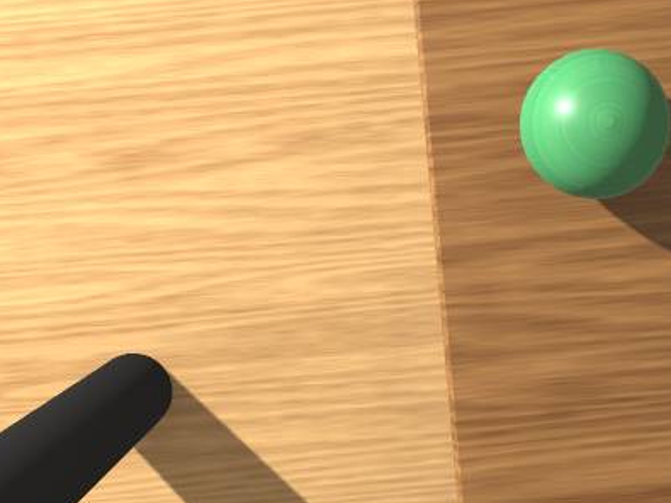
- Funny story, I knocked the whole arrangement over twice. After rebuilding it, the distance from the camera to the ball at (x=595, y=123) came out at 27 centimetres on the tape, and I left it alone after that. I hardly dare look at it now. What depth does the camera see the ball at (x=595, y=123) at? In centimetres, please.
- The camera sees the ball at (x=595, y=123) at a depth of 27 centimetres.
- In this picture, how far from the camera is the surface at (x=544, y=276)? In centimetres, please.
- Seen from the camera, the surface at (x=544, y=276) lies at a depth of 31.9 centimetres.
